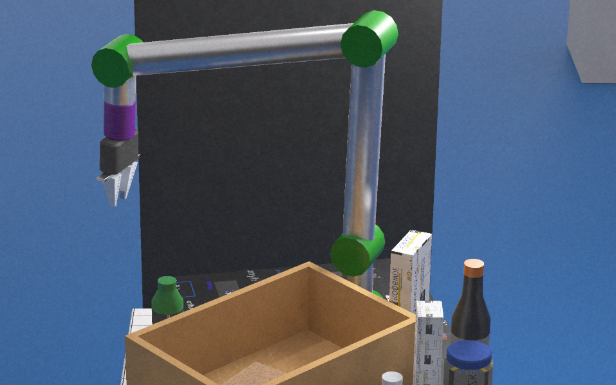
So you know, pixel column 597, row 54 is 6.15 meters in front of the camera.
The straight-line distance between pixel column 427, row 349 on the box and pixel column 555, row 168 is 2.82 meters.
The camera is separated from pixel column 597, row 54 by 6.15 meters.
